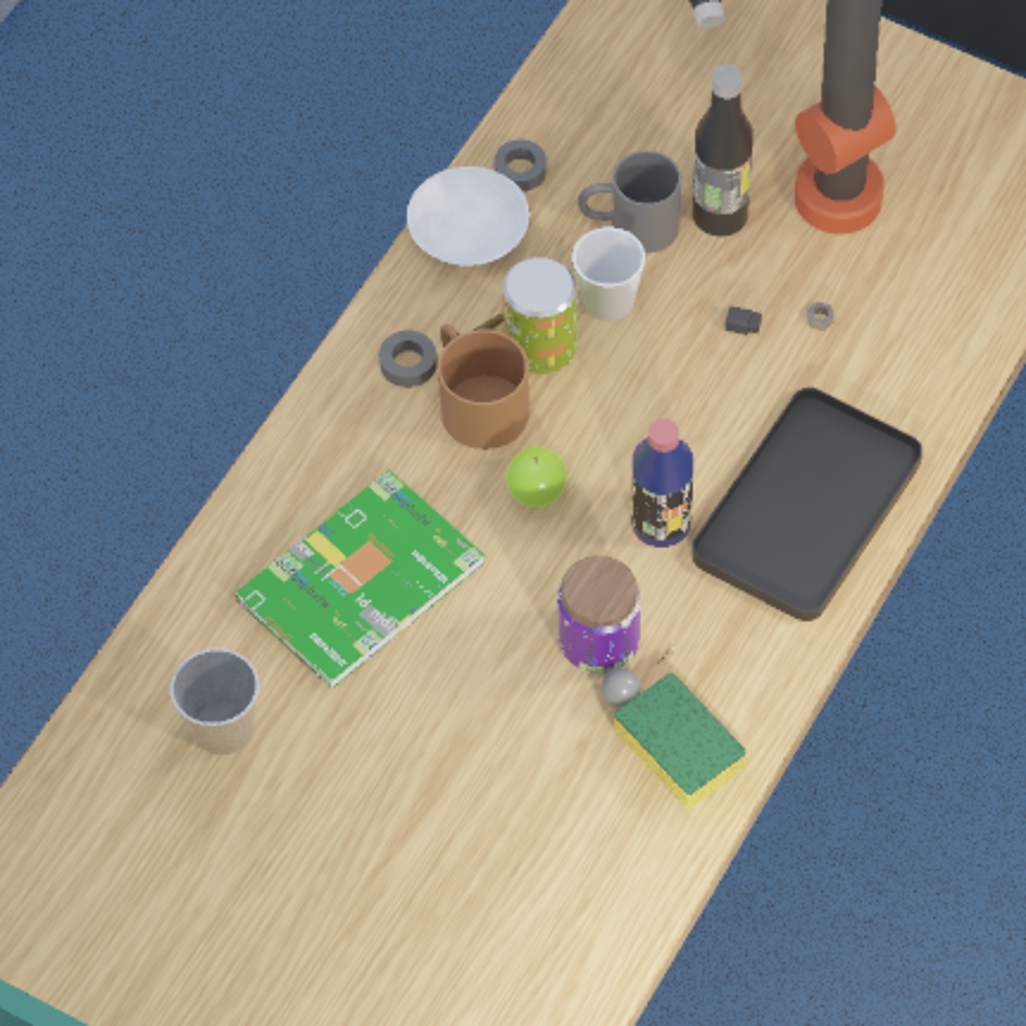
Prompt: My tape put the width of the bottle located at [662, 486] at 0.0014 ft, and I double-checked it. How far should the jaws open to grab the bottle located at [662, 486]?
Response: Roughly 0.2 ft. The 0.0014 ft figure must have the wrong number or unit.

